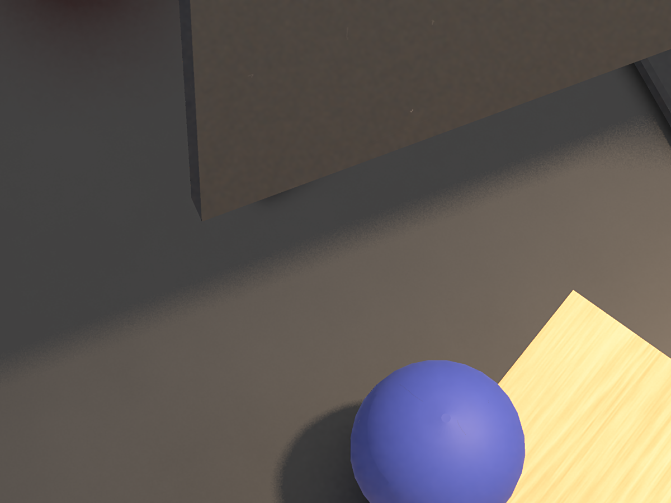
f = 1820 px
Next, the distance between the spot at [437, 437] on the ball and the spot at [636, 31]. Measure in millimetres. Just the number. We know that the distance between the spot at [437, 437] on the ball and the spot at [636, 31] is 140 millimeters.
140

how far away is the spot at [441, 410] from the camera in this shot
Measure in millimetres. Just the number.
571

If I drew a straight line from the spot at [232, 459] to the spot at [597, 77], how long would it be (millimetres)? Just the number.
205

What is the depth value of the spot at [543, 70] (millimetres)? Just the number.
525

